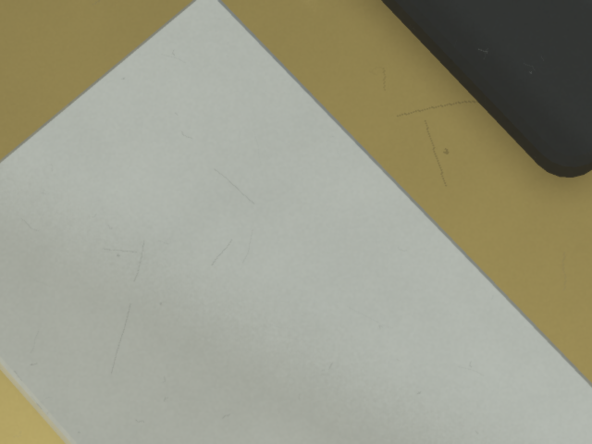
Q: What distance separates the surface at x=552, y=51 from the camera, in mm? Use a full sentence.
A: Seen from the camera, the surface at x=552, y=51 lies at a depth of 446 millimeters.
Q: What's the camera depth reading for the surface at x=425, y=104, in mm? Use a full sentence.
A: Measured from the camera, the surface at x=425, y=104 is 455 millimeters away.
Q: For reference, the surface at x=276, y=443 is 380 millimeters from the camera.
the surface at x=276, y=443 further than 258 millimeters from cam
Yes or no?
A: yes
